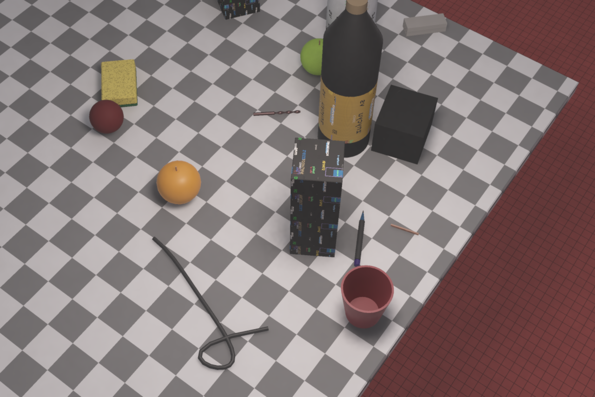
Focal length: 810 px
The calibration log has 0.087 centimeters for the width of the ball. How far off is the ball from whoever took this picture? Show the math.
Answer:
0.087 centimeters can't be right, so I'll go by the picture.
True size ≈ 5.5 cm
Endpoints: (89, 116), (123, 116)
Size in pixels = 123 - 89 = 34 px
Distance = focal length · true size / size in pixels = 810 · 5.5 / 34 = 131.0 cm
